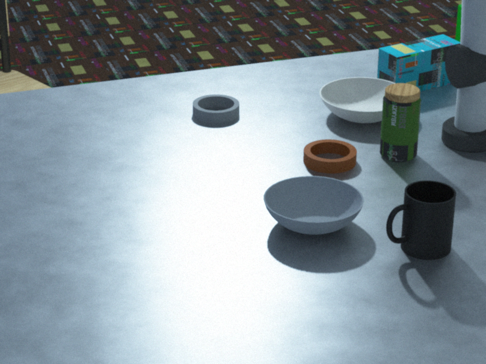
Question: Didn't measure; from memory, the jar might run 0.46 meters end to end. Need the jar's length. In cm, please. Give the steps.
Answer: Depth ≈ 234.0 cm
Opposite edges: (398, 162), (403, 83)
Size in the image = sqrt((403 - 398)^2 + (162 - 83)^2) = 79 px
Focal length ≈ 1230 px
Physical size = depth * size in the image / focal length = 234.0 * 79 / 1230 = 15.0 cm
